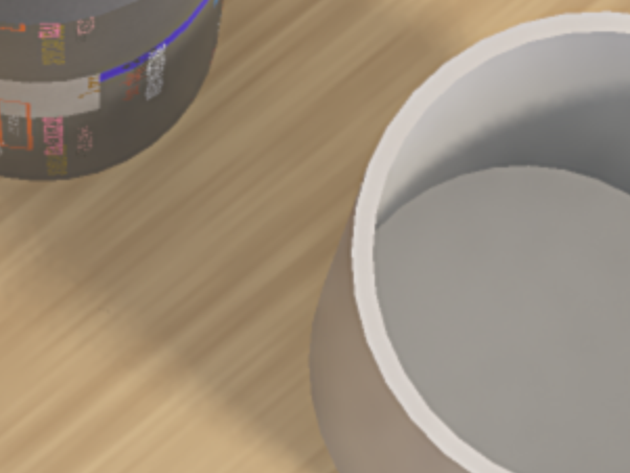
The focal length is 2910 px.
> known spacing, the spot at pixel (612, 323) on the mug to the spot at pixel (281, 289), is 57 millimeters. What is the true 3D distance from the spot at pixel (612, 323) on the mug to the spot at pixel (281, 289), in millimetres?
57 millimeters
